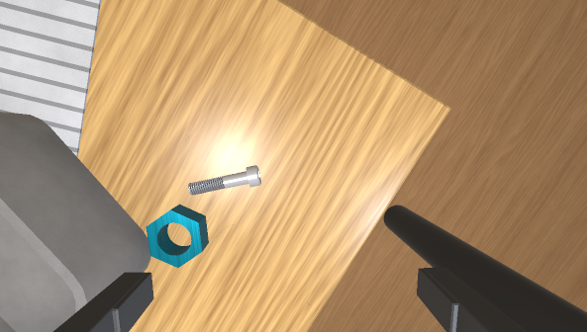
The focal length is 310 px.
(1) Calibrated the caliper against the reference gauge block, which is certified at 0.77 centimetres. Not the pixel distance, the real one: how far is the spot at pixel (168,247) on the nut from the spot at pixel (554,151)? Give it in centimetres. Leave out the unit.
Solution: 124.6
